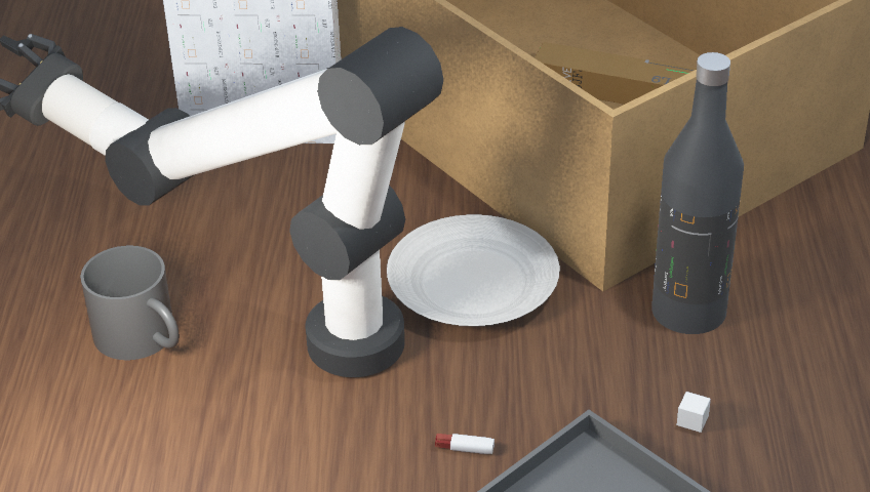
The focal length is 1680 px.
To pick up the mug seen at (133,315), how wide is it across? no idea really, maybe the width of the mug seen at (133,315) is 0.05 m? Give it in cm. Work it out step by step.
Distance: about 165.7 cm
Edges: (87, 311), (169, 293)
Apparent size = sqrt((169 - 87)^2 + (311 - 293)^2) = 84 px
Physical size = distance * apparent size / focal length = 165.7 * 84 / 1680 = 8.3 cm
